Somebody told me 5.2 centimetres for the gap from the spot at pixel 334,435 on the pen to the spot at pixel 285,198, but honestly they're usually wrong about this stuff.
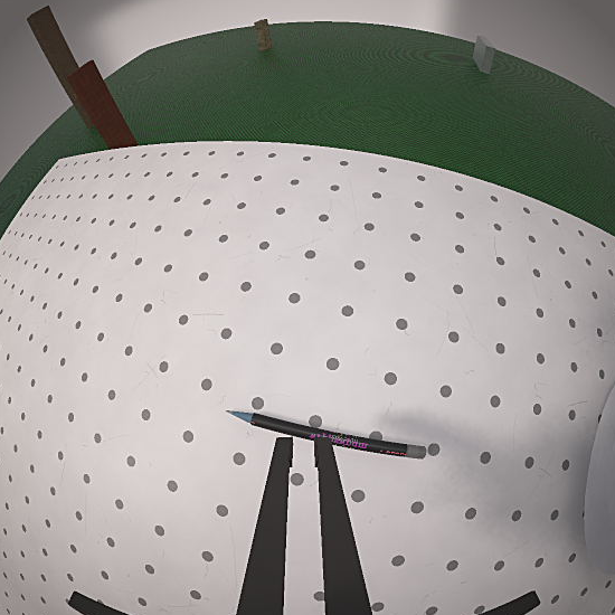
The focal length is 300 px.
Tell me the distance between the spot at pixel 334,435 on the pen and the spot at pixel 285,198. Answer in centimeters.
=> Approximately 20.2 centimetres.
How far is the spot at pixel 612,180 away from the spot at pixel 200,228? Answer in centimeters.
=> It's about 250.9 centimetres.
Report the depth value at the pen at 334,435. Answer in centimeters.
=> The pen at 334,435 sits about 16.4 centimetres away.
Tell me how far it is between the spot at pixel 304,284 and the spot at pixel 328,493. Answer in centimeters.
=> About 15.2 centimetres.
